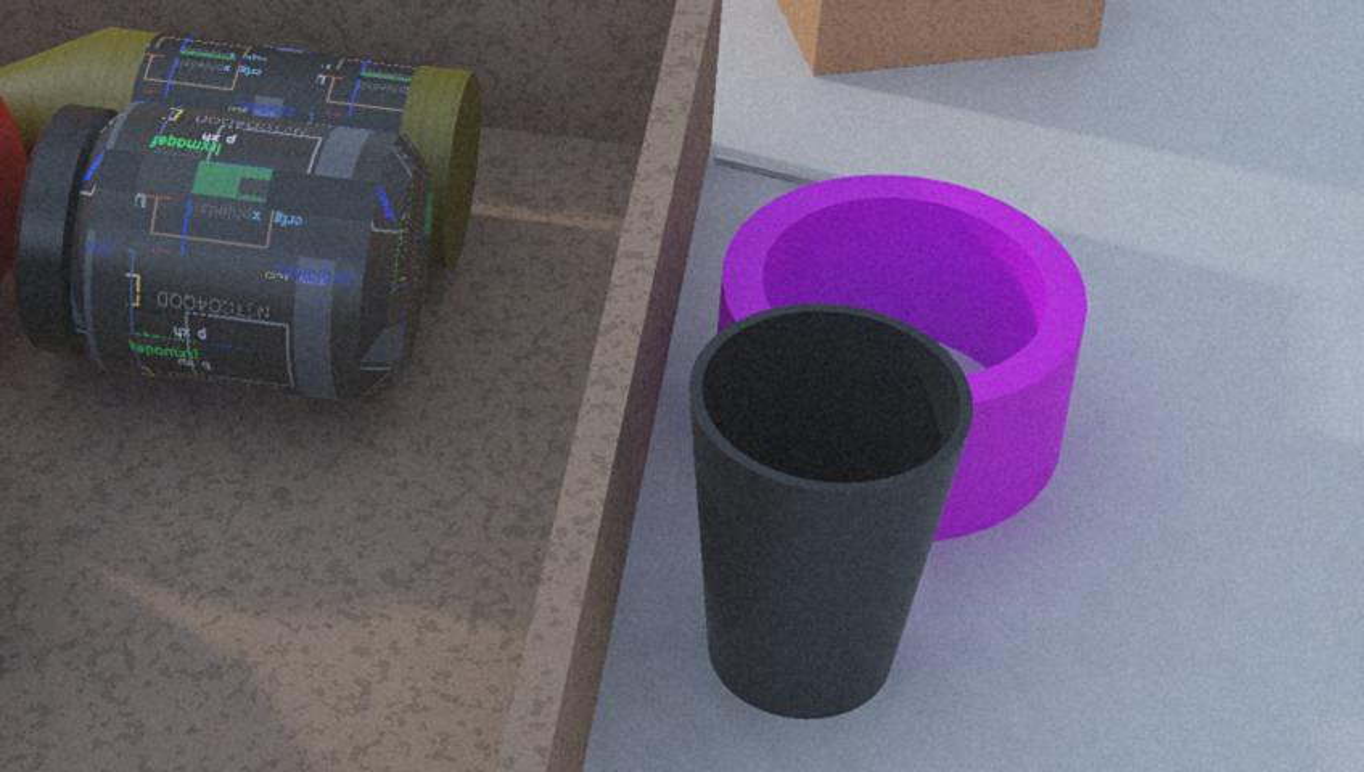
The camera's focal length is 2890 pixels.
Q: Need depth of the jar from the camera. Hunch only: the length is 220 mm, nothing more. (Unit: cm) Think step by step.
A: Physical size ≈ 10.9 cm
Endpoints: (16, 223), (426, 274)
Size in pixels = sqrt((426 - 16)^2 + (274 - 223)^2) = 413 px
Distance from the camera = focal length * physical size / size in pixels = 2890 * 10.9 / 413 = 76.3 cm
